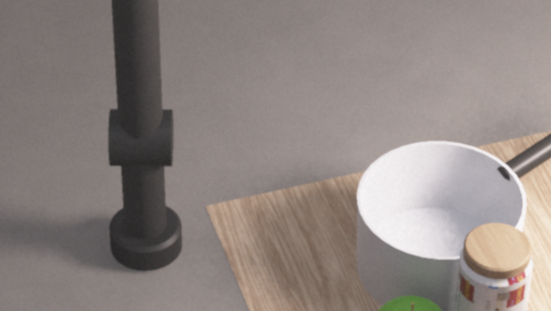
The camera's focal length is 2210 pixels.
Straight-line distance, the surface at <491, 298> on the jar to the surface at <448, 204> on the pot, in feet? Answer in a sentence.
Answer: I'd say 0.8 feet.
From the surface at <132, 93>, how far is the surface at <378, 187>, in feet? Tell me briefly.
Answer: Around 1 foot, point to point.
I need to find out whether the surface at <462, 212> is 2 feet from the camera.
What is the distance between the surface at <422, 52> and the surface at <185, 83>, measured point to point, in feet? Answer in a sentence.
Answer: It comes to 0.9 feet.
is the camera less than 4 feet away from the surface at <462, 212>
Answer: Nope
